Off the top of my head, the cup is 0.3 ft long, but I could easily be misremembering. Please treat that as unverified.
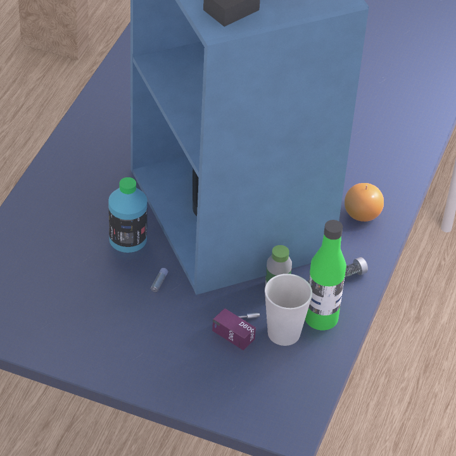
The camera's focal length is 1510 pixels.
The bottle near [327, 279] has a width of 0.2 ft.
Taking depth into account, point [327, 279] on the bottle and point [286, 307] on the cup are 0.4 ft apart.
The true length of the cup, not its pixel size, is 0.4 ft.
